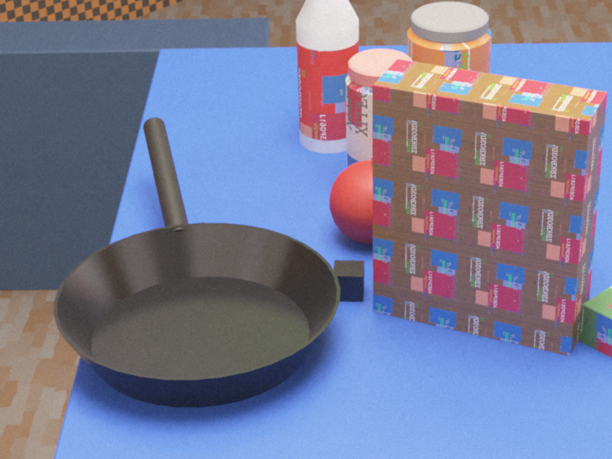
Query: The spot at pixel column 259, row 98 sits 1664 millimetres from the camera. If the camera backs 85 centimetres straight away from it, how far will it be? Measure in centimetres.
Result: Going by the figure you gave, it's 251.4 centimetres.
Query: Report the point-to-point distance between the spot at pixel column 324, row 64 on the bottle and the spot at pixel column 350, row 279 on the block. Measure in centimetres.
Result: Straight line: 29.5 centimetres.
